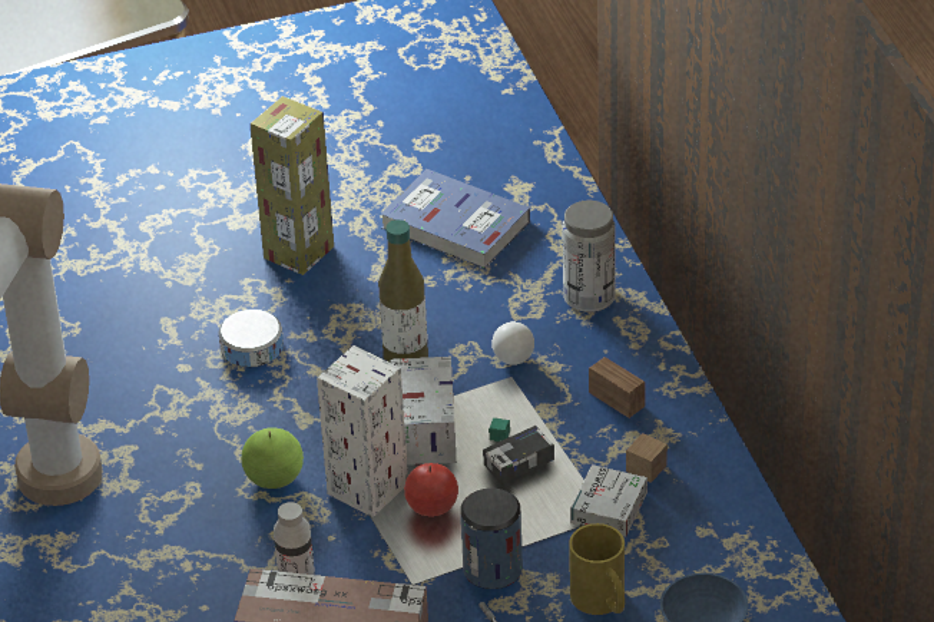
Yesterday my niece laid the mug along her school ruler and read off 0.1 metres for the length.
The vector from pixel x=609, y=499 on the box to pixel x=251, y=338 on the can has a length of 0.5 metres.
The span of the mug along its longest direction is 0.1 metres.
